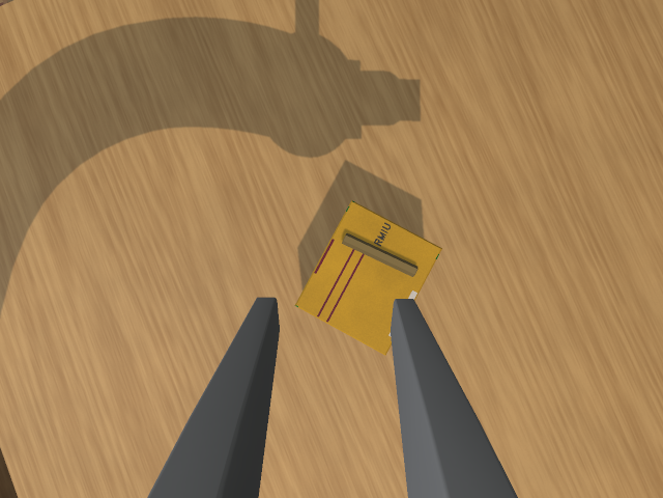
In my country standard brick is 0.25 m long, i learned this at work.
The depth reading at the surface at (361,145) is 0.273 m.
